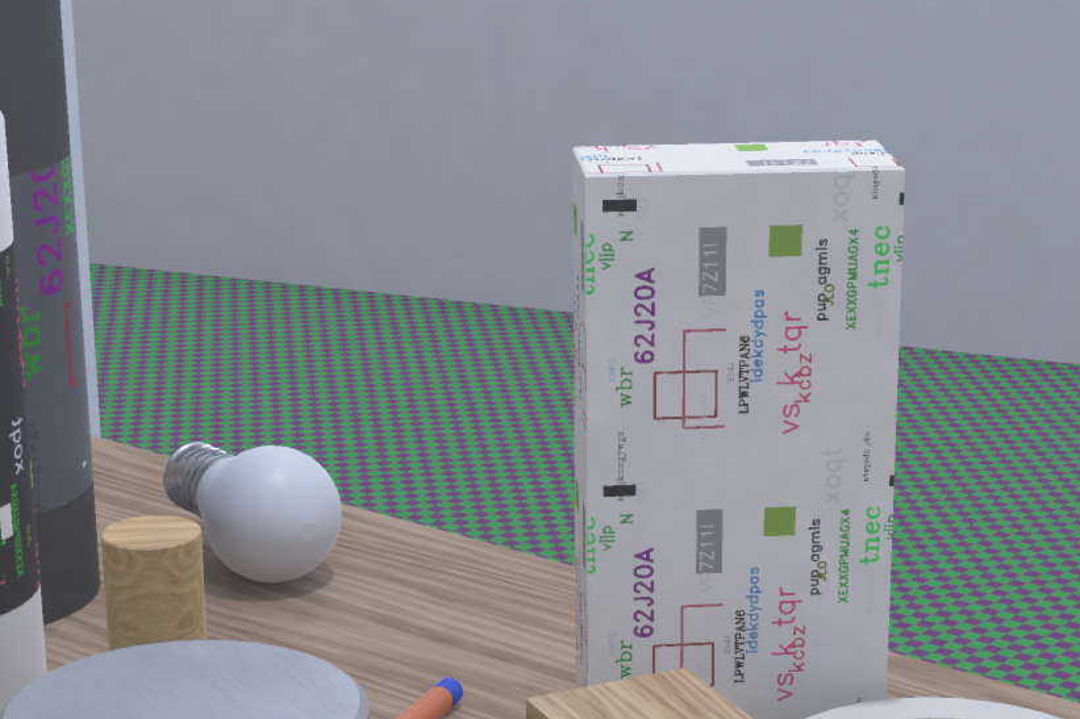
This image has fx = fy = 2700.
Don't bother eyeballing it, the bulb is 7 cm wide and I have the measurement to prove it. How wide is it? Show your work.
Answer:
True size = 7.0 cm (given)
No estimate is needed, so the answer is 7.0 cm.
